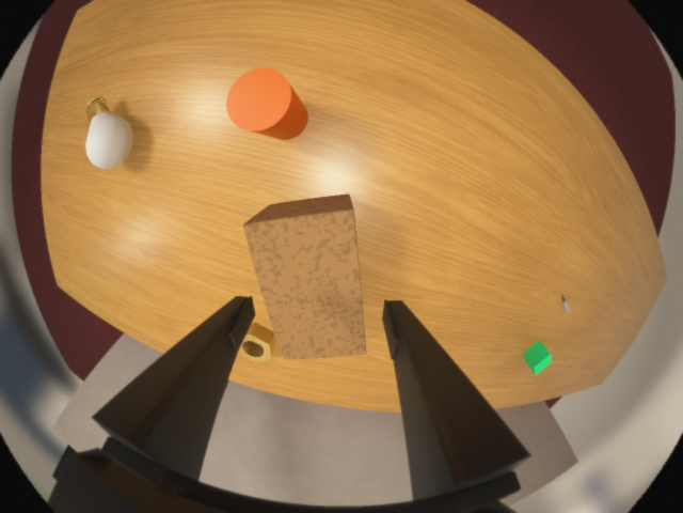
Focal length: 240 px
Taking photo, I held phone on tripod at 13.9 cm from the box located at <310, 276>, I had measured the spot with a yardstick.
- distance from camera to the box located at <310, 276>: 13.9 cm
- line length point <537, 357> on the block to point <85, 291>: 69.2 cm
